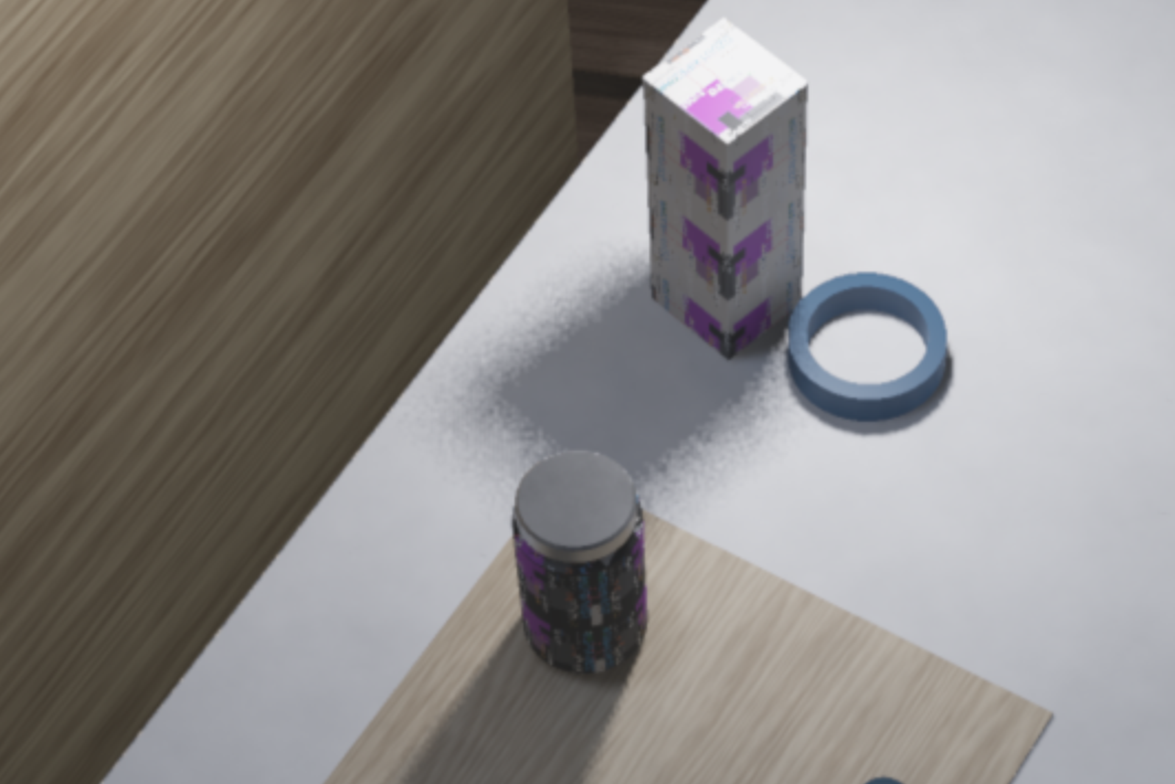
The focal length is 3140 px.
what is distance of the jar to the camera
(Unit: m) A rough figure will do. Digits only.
1.8
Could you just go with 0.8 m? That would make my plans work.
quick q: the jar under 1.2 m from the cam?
no
